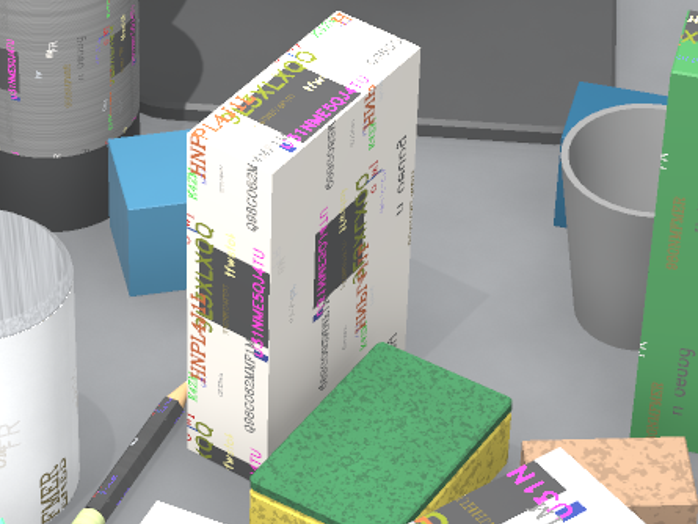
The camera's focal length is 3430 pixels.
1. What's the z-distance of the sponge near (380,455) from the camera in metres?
1.29
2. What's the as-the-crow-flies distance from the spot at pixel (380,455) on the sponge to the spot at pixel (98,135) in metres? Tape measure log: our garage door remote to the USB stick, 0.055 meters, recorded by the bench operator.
0.21
